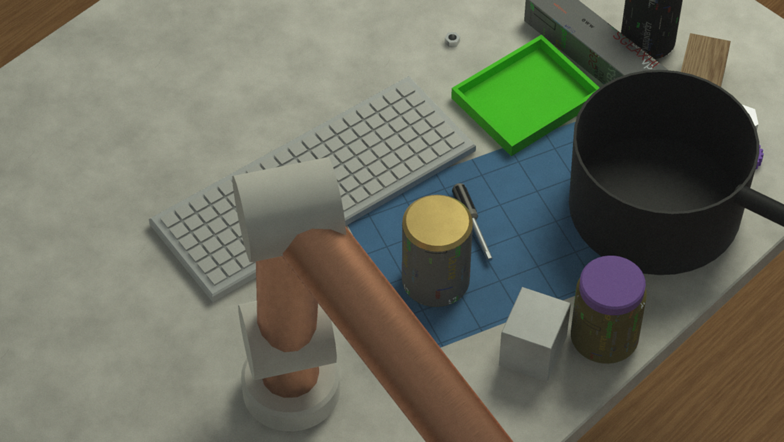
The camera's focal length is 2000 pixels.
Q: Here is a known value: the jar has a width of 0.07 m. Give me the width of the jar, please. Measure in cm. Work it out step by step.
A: Physical size = 7.0 cm, as given
There's nothing to calculate: the width is 7.0 cm.
